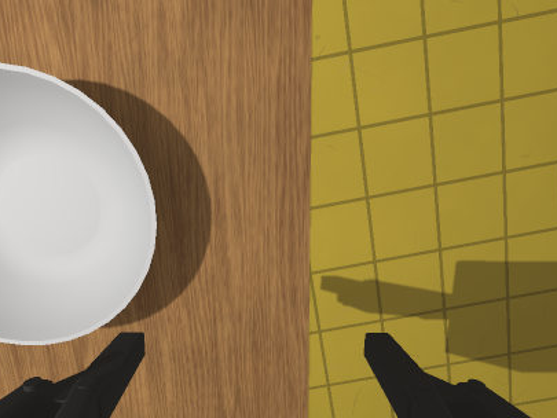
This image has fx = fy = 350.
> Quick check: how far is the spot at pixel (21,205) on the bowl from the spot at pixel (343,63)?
roughly 24.1 cm
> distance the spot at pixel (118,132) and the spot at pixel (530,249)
roughly 29.9 cm
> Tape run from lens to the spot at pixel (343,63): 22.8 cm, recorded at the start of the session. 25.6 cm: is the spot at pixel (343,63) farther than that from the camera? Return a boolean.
false
